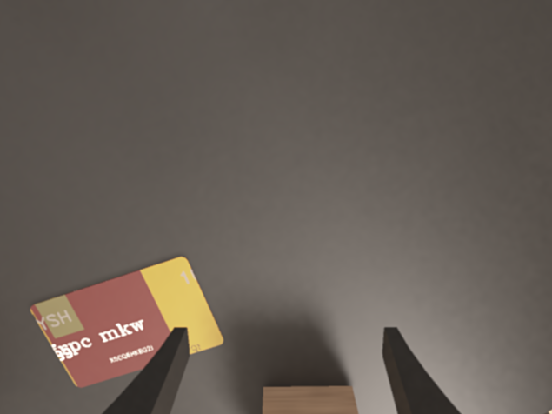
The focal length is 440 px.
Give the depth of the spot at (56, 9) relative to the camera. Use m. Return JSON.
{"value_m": 0.187}
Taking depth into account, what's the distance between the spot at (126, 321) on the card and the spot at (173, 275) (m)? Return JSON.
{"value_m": 0.037}
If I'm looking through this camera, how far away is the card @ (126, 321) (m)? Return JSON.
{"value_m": 0.233}
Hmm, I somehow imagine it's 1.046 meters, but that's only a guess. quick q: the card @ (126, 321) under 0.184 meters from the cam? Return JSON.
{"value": false}
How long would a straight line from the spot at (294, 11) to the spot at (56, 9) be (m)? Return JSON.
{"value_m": 0.099}
